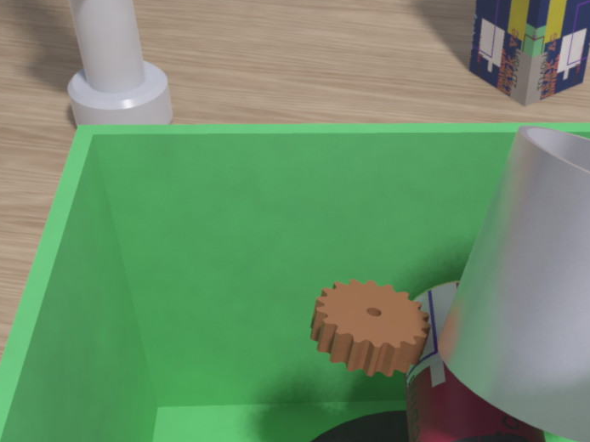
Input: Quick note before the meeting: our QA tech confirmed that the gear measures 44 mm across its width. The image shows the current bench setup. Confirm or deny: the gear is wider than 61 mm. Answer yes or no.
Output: No.
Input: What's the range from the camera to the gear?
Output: 340 mm.
